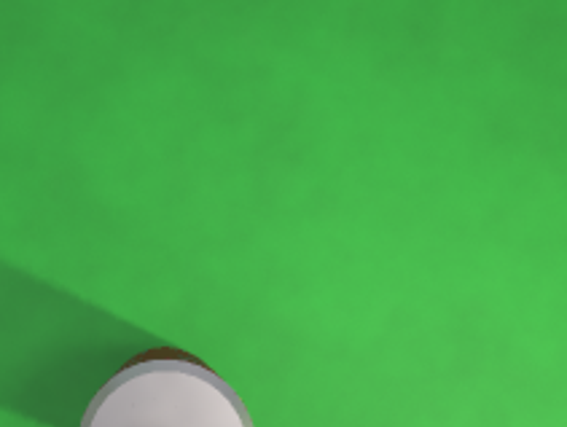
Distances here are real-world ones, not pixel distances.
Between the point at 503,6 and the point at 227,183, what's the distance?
19.7 cm
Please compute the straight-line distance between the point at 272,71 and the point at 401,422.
21.7 cm
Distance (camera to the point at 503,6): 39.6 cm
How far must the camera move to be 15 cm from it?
24.6 cm
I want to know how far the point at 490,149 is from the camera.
37.7 cm
